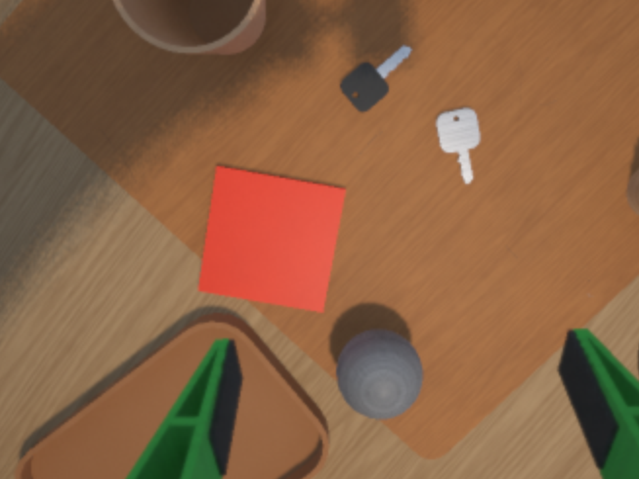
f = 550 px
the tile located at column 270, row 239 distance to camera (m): 0.39
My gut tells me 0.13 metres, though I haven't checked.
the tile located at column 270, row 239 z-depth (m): 0.39
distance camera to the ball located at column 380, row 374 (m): 0.36
